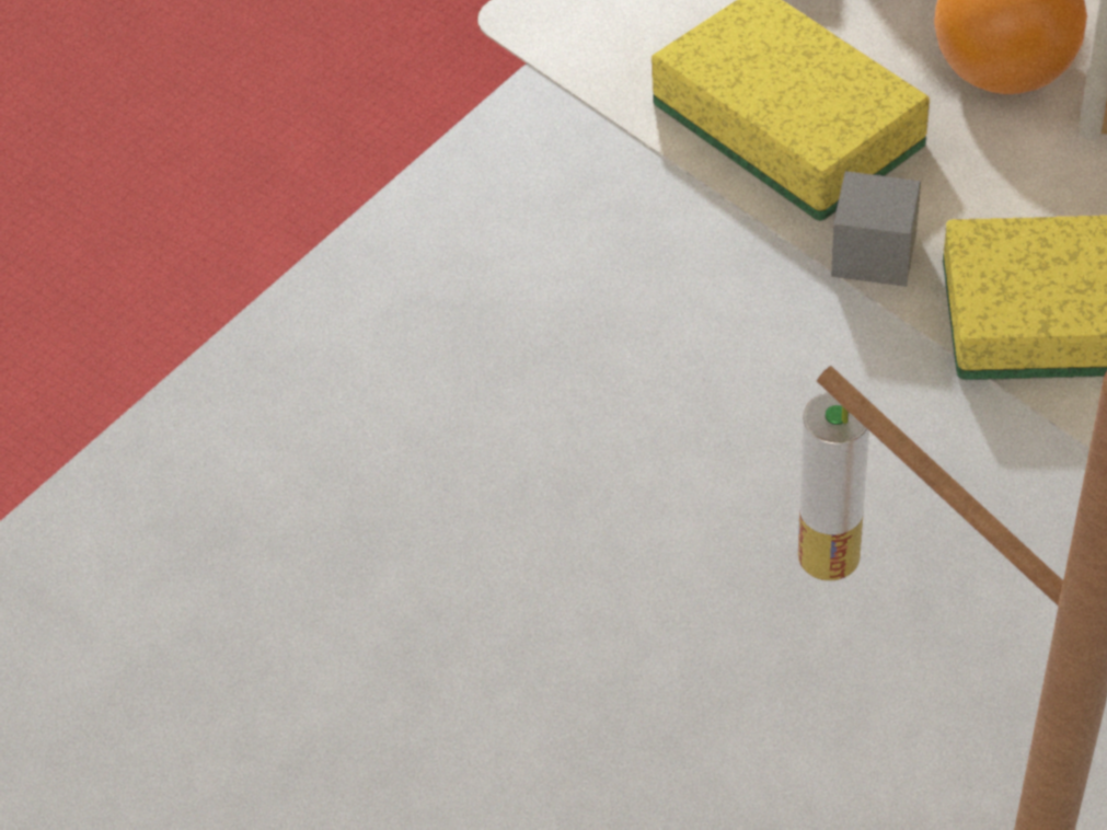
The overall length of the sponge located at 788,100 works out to 117 millimeters.
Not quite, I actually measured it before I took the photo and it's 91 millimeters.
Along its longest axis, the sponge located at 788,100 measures 91 millimeters.
